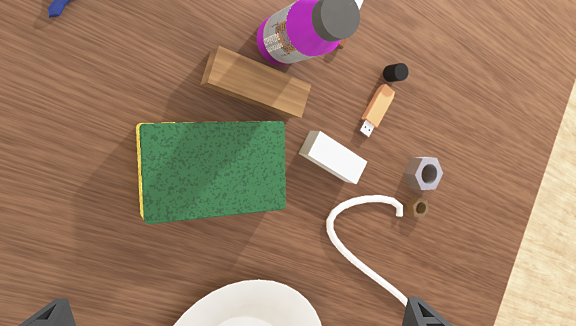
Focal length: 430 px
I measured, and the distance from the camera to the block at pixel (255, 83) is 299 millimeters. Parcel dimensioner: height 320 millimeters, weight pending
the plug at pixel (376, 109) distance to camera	358 millimeters
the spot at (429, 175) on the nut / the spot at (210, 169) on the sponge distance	209 millimeters
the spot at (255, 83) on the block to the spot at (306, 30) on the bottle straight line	58 millimeters
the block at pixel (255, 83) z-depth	299 millimeters
